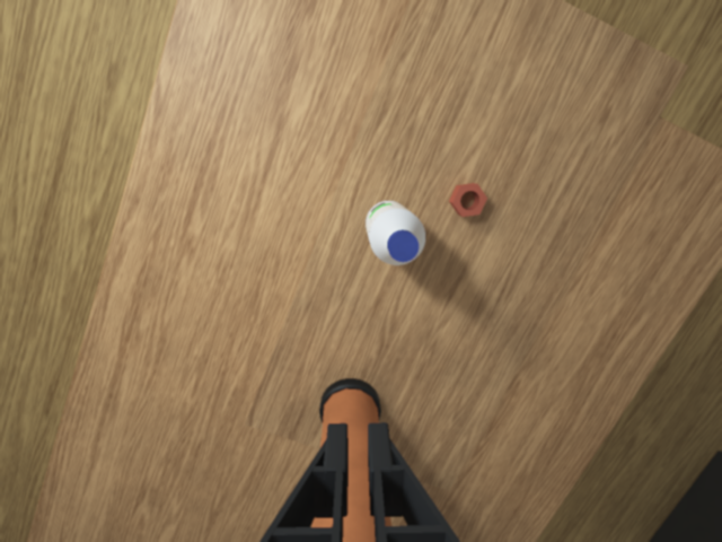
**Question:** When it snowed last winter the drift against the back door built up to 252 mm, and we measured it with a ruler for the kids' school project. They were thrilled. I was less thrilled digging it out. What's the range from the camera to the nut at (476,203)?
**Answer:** about 514 mm

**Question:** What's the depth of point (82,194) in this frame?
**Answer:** about 1145 mm

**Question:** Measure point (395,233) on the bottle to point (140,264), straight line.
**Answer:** about 362 mm

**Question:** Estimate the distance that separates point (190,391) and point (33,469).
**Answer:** about 1285 mm

